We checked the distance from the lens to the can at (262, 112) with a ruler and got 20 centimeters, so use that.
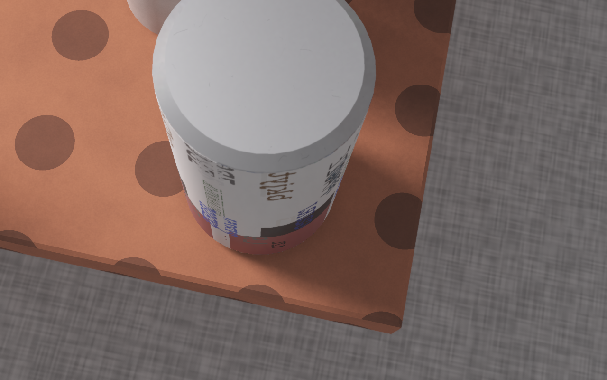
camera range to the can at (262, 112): 20 centimeters
